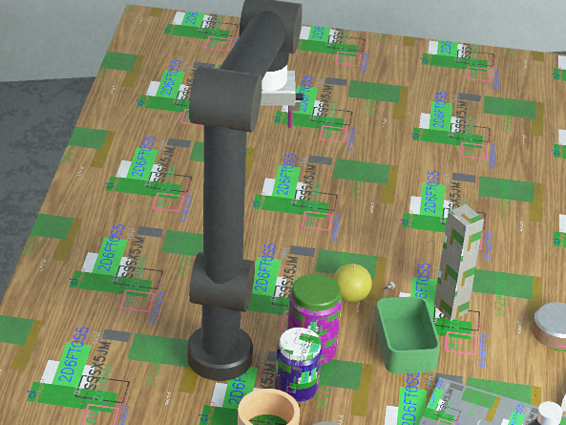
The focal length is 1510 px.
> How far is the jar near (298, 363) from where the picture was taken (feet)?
7.4
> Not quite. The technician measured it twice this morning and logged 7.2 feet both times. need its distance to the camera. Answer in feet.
7.2
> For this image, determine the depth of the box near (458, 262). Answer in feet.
7.7
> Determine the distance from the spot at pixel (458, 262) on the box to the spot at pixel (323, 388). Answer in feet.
0.9
